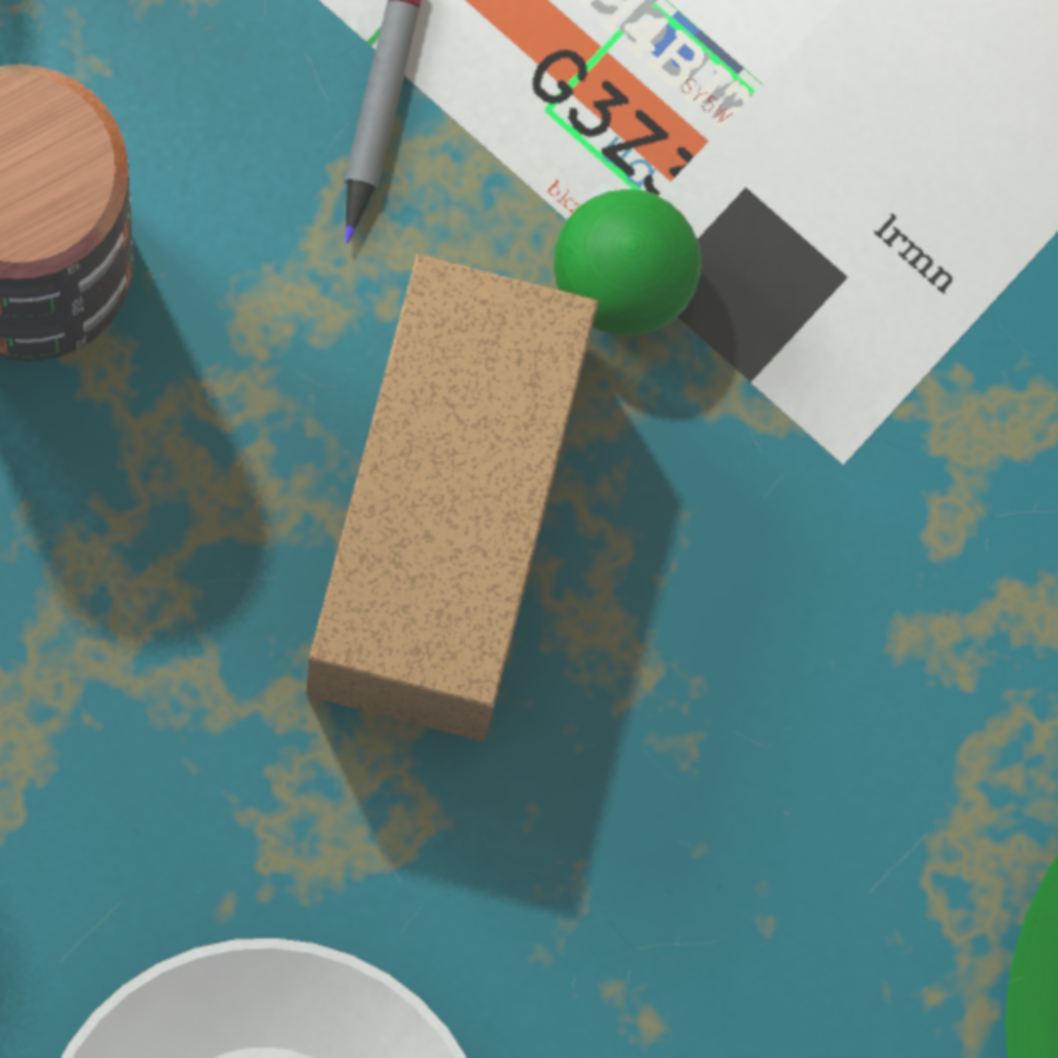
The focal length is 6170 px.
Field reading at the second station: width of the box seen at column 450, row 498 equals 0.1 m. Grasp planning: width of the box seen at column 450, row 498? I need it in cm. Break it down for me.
Physical size = 10.0 cm (from the question)
Answer: 10.0 cm
